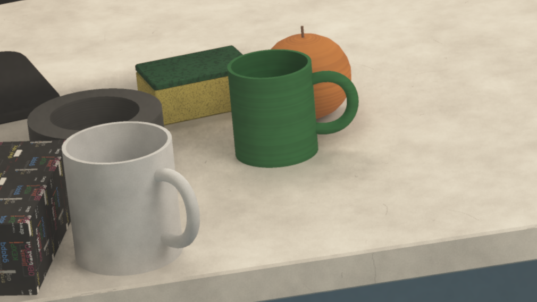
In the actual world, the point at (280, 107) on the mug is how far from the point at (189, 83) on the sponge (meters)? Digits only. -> 0.15
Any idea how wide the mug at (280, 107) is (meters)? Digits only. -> 0.11
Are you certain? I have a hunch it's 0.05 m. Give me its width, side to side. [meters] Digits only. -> 0.11
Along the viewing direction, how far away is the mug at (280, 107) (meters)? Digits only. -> 1.7
